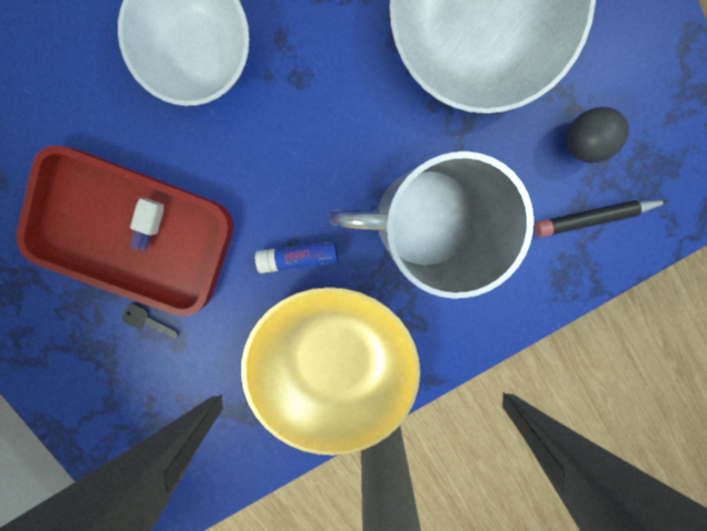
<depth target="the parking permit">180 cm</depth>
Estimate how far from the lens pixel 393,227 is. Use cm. 30.8 cm
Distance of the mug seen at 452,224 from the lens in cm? 30.7 cm
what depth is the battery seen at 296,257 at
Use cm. 29.8 cm
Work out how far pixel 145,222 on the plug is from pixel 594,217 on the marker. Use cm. 35.7 cm
